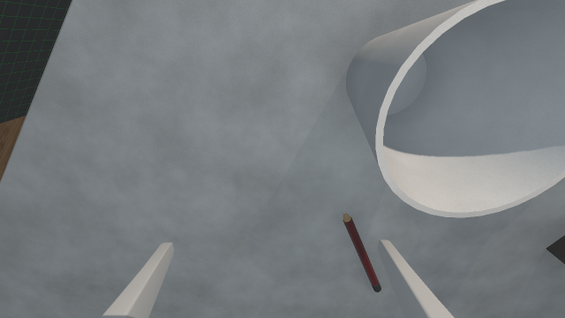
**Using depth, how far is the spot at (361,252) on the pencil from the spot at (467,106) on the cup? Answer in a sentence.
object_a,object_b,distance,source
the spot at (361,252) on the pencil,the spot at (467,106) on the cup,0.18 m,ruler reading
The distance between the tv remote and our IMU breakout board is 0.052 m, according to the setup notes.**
That's given as 0.18 m.

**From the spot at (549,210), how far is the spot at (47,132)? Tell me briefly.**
Straight line: 0.494 m.

